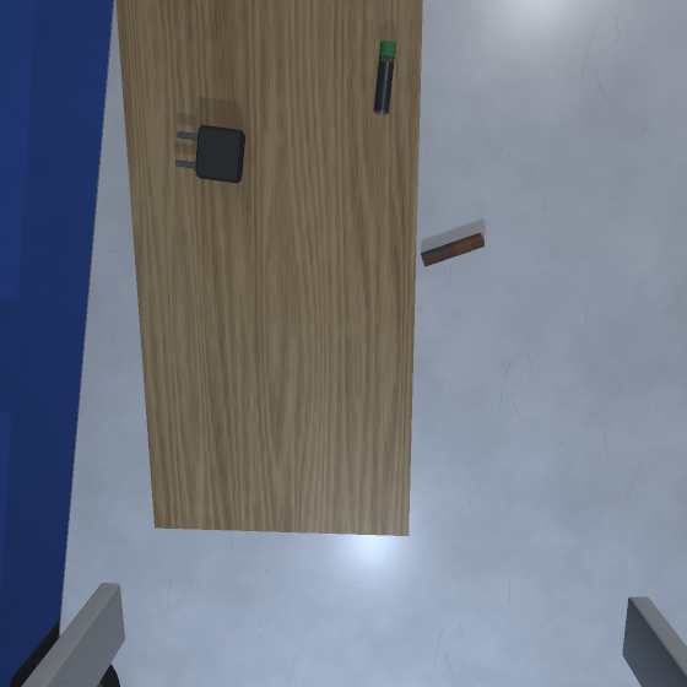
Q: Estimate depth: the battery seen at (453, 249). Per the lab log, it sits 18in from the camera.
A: It's 18in, as stated.
